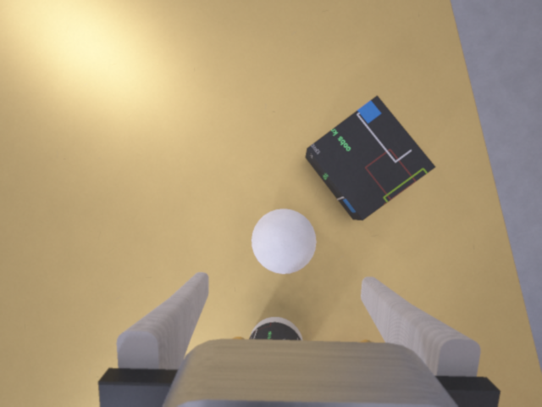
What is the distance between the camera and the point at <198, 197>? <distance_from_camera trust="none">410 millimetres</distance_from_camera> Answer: About 328 millimetres
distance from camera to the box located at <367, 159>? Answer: About 267 millimetres
